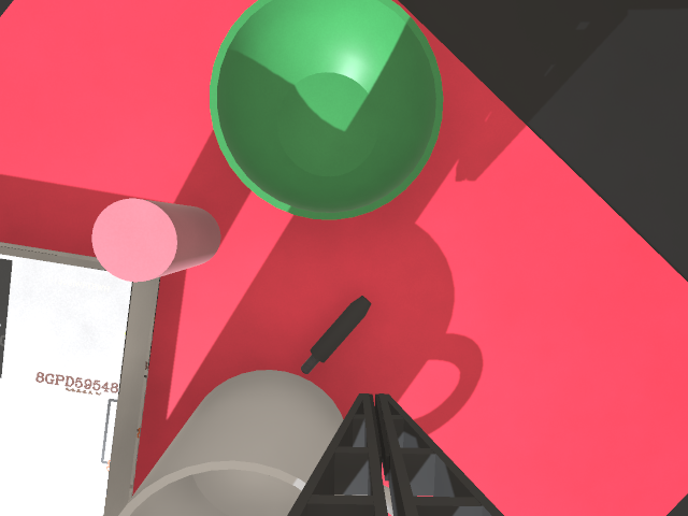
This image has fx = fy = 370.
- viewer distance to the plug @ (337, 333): 18.7 centimetres
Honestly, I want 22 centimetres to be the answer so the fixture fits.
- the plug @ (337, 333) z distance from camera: 18.7 centimetres
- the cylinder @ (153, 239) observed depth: 13.6 centimetres
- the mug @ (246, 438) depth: 13.5 centimetres
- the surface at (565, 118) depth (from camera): 19.3 centimetres
